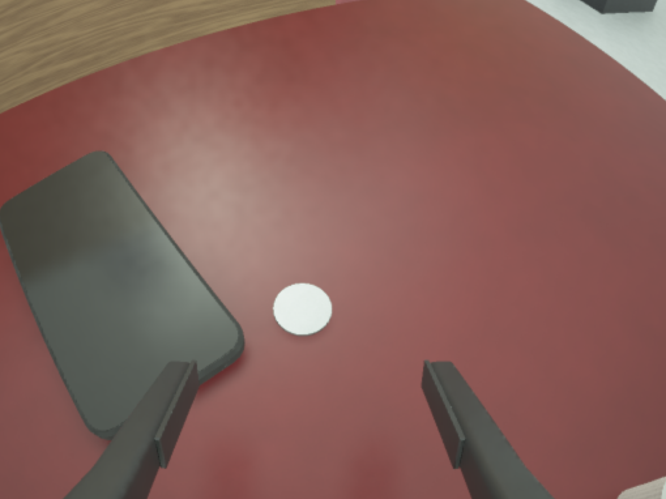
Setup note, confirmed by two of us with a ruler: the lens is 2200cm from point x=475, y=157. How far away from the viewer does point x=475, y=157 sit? I think there's been a mix-up: it looks like 24.9cm, not 2200cm.
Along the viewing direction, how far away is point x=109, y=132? 24.4cm.
